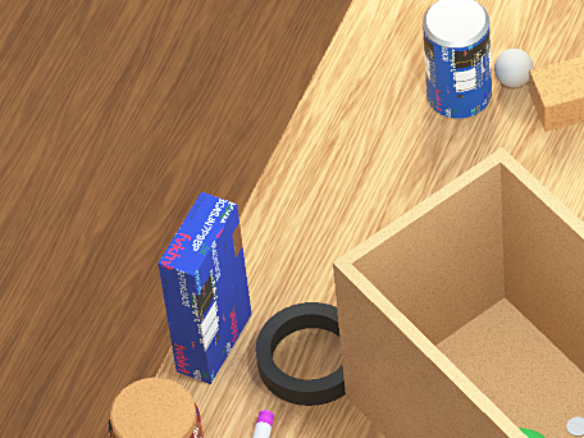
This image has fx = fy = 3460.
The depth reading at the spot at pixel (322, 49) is 15 ft.
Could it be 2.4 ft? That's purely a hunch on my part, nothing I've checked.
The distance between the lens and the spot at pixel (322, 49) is 15 ft.
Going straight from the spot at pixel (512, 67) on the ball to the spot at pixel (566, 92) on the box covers 0.2 ft.
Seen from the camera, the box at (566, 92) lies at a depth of 11.3 ft.
